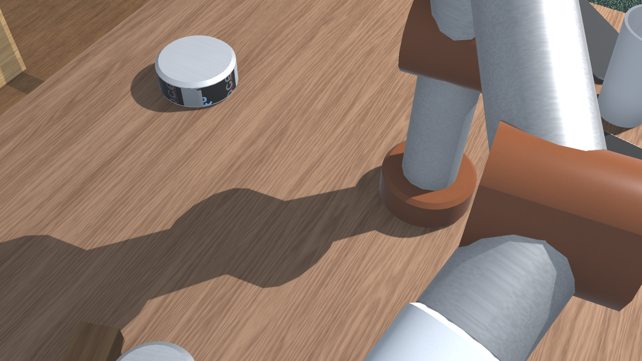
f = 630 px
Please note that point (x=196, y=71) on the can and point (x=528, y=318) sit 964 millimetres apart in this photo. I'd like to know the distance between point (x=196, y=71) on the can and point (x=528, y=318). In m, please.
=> 0.964 meters
